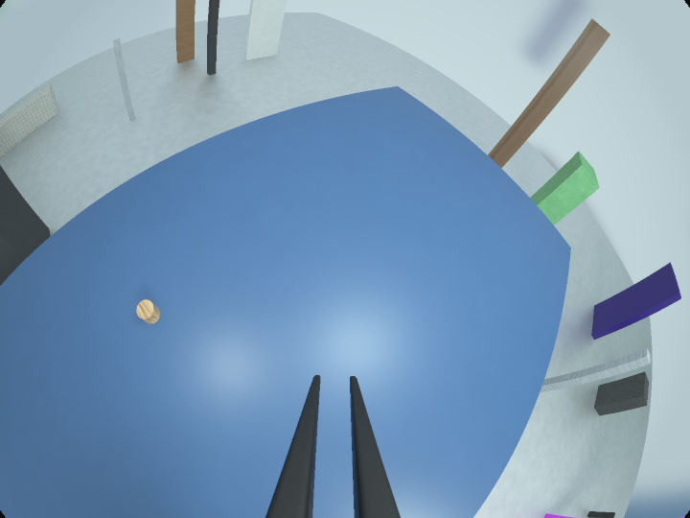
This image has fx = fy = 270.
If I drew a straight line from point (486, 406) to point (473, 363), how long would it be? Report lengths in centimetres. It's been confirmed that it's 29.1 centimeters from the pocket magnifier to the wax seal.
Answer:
Around 8.3 centimeters, point to point.
